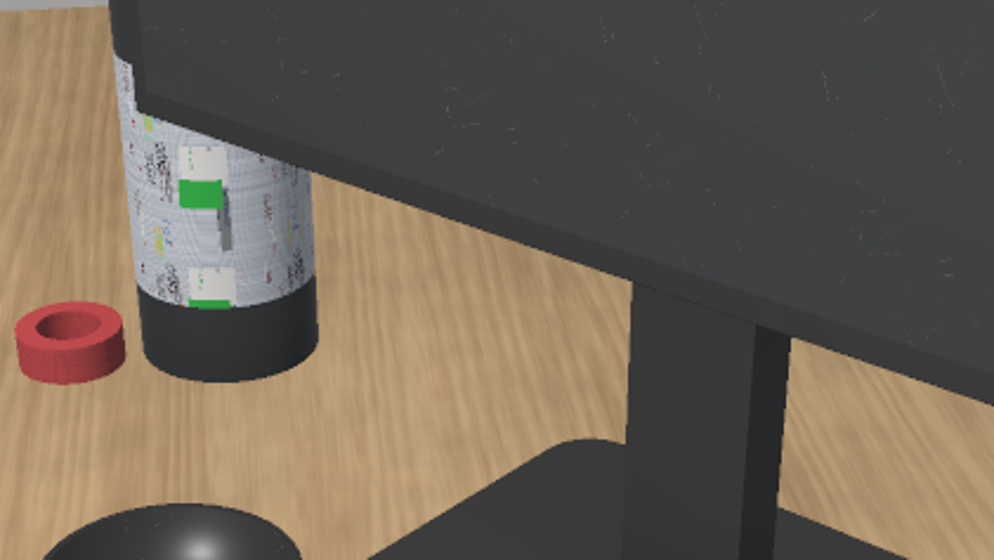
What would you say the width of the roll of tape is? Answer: 5.1 centimetres
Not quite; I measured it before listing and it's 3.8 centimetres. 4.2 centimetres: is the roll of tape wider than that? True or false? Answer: false
